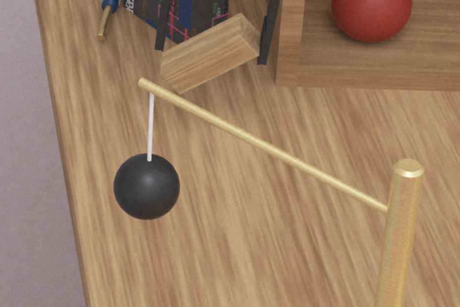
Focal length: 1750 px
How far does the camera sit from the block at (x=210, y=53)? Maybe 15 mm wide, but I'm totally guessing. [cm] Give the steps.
Real size ≈ 3.4 cm
Opposite edges: (199, 33), (220, 74)
Size in pixels = √((220 − 199)² + (74 − 33)²) = 46 px
Distance = focal length × real size / size in pixels = 1750 × 3.4 / 46 = 129.3 cm
